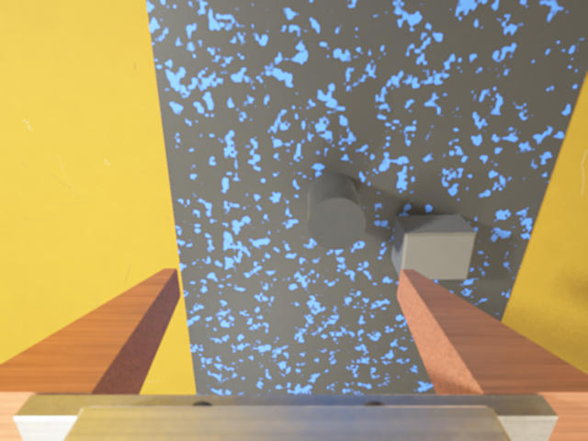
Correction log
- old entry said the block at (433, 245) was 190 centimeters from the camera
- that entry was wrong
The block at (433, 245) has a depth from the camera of 19 centimeters.
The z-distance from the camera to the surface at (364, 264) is 23 centimeters.
